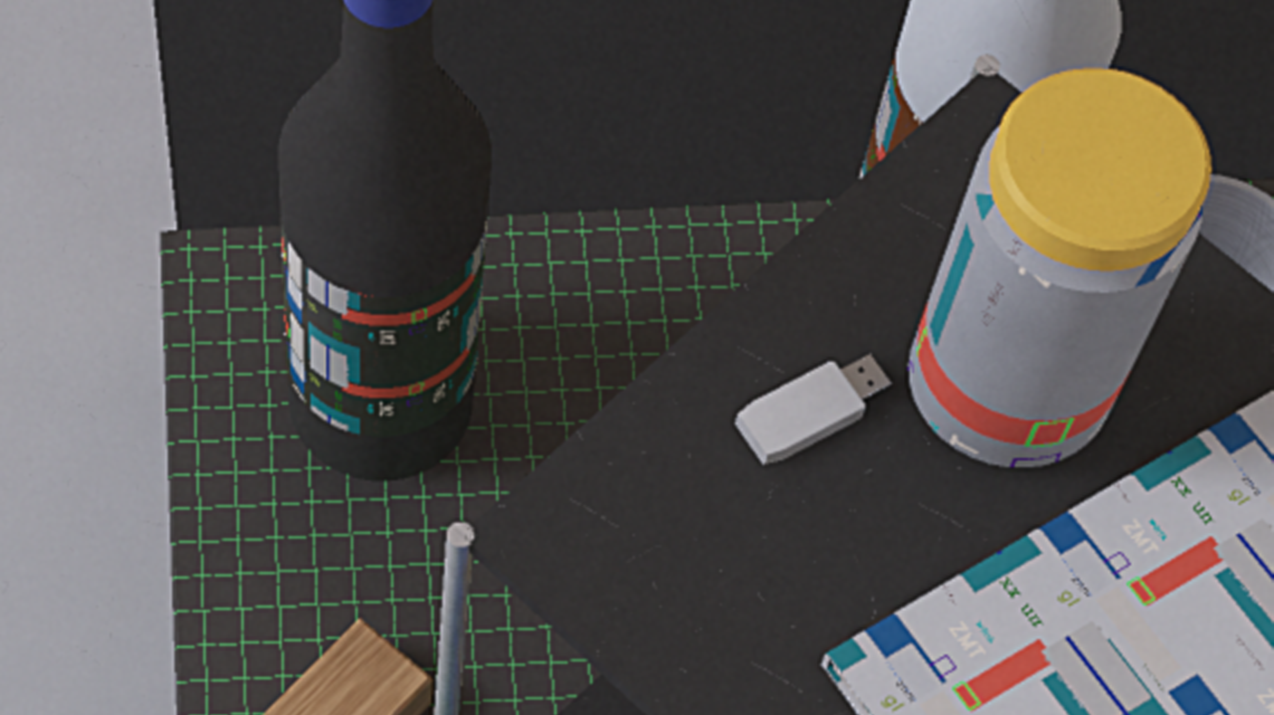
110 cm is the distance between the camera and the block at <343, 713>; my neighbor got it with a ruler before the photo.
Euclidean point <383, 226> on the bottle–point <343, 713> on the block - 20 cm
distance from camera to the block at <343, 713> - 110 cm
